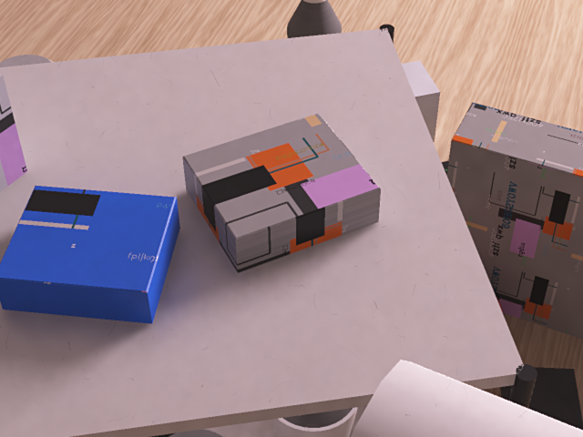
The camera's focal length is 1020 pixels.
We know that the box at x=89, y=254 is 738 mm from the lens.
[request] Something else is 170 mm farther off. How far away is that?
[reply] 908 mm
